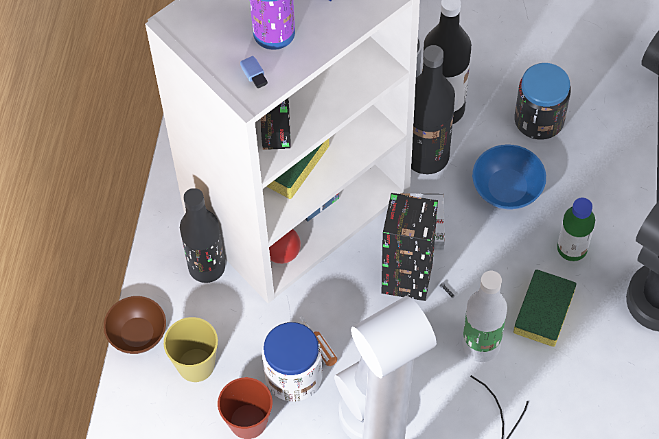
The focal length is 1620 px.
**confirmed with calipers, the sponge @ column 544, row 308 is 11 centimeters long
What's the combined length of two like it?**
22 centimeters

